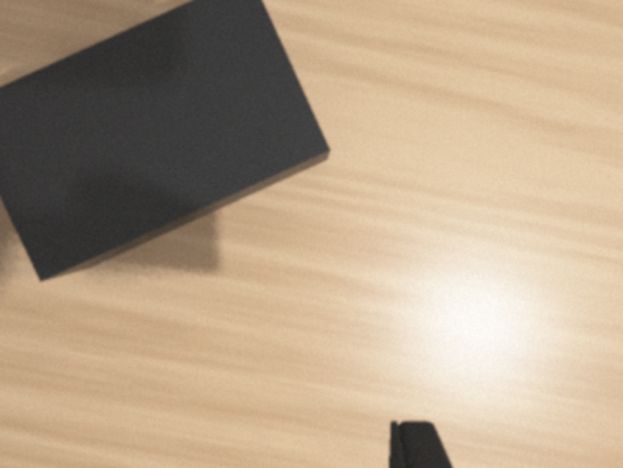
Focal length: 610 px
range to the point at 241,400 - 20.5 cm.
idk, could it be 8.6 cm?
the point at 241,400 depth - 20.5 cm.
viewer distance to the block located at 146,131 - 16.5 cm.
